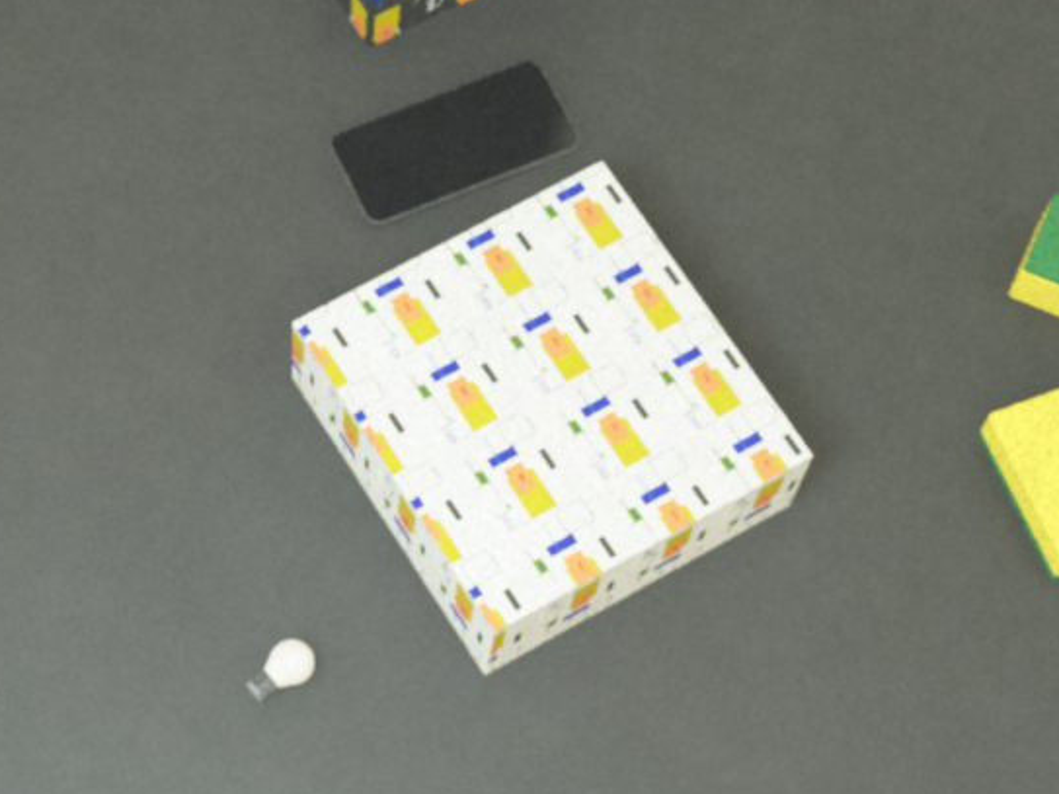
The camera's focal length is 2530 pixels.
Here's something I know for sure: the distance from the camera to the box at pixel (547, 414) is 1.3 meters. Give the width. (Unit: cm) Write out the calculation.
Distance = 130.0 cm (from the question)
Opposite edges: (382, 516), (704, 307)
Span in pixels = √((704 − 382)² + (516 − 307)²) = 384 px
Actual span = distance × span in pixels ÷ focal length = 130.0 × 384 ÷ 2530 = 19.7 cm
